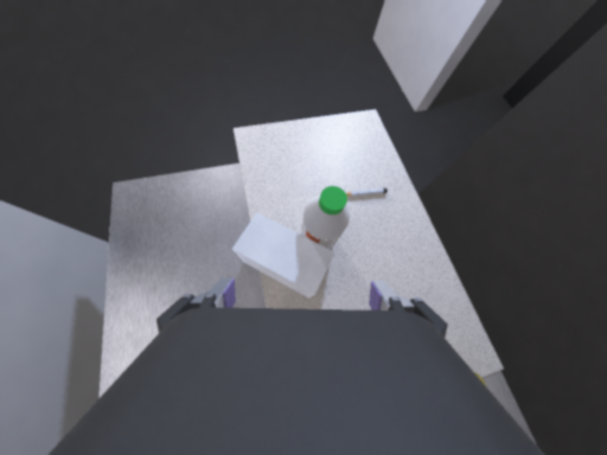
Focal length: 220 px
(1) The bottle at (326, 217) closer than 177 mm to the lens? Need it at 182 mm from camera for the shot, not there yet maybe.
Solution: No.
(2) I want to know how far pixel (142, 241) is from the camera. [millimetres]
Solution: It's roughly 347 mm from the lens.
